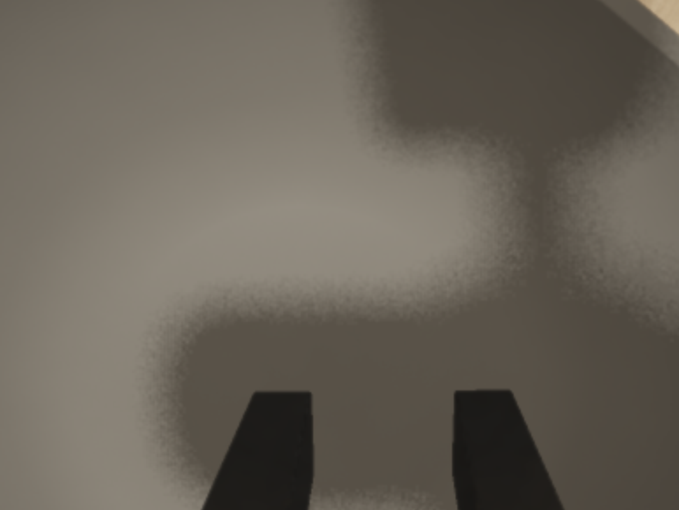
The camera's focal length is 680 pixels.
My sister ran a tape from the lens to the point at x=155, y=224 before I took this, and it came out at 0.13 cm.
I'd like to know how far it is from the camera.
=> About 0.13 metres, going by the photo. Is 0.13 cm a typo?
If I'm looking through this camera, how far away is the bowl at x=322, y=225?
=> It's about 0.129 metres away.
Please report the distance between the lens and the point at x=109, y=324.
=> That's 0.136 metres.
